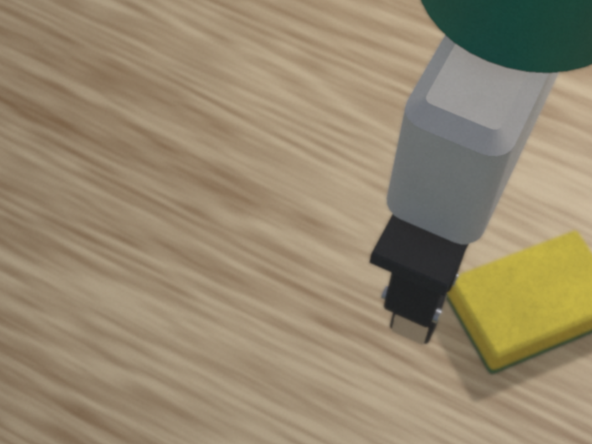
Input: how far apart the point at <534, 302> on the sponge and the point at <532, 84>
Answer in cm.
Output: ~39.4 cm
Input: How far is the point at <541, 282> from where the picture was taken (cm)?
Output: ~65.4 cm
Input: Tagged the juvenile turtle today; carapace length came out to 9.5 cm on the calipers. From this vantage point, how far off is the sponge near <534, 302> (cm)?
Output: ~64.7 cm
